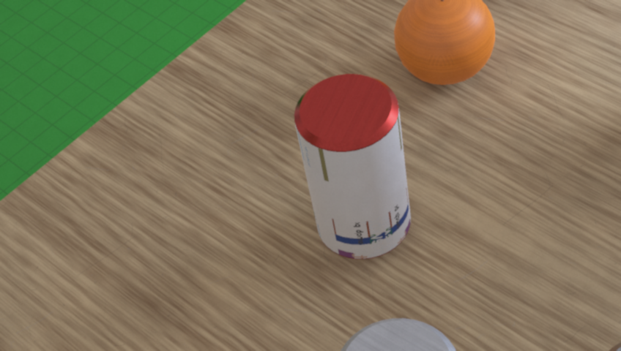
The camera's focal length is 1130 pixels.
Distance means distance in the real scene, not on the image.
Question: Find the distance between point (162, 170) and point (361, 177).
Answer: roughly 21 centimeters

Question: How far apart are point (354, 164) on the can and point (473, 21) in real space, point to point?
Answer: roughly 19 centimeters

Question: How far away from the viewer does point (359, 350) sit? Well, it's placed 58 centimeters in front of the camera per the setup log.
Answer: 58 centimeters

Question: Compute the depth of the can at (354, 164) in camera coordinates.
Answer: roughly 68 centimeters

